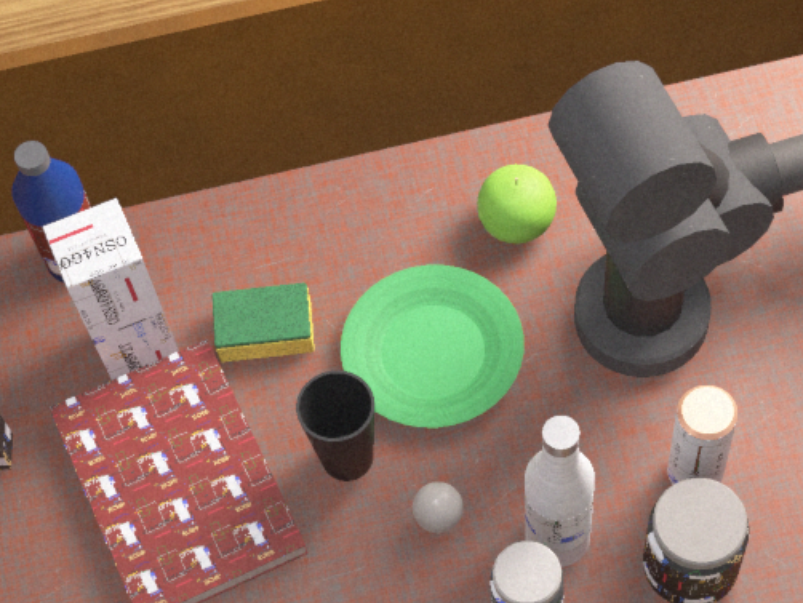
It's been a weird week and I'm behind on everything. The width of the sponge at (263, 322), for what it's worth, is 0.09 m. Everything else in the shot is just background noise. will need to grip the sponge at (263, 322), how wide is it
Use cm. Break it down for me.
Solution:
Physical size ≈ 9.0 cm, as given
No estimate is needed, so the answer is 9.0 cm.
